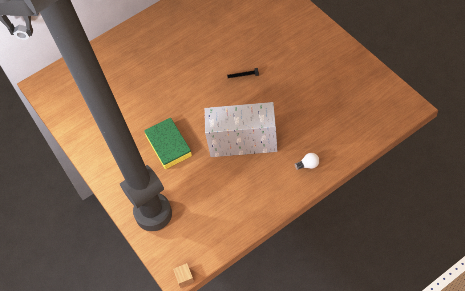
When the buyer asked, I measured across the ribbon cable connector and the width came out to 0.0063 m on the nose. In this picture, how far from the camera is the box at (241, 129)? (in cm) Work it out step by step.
Physical span ~ 15.2 cm
Edges: (205, 132), (275, 126)
Apparent span = sqrt((275 - 205)**2 + (132 - 126)**2) = 70 px
Focal length ~ 660 px
Distance = focal length * physical span / apparent span = 660 * 15.2 / 70 = 143.3 cm
